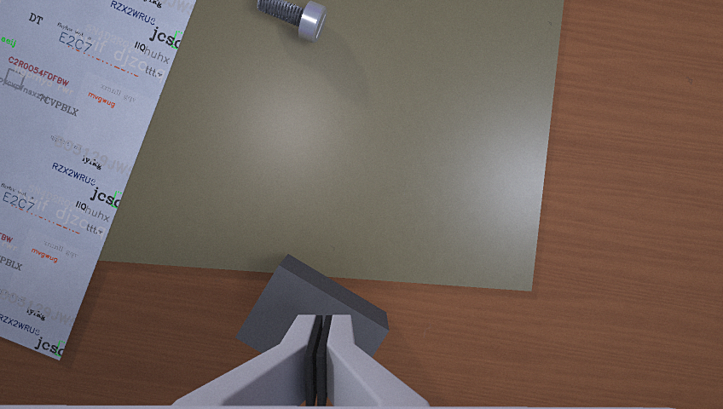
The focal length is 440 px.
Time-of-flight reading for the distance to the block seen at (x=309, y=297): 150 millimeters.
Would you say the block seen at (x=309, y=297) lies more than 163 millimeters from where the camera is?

no

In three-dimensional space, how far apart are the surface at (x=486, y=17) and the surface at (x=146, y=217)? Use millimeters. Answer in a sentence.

I get 146 millimeters.

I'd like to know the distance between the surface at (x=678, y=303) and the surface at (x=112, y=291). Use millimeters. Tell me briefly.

220 millimeters

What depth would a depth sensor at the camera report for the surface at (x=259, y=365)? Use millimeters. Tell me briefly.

97 millimeters.

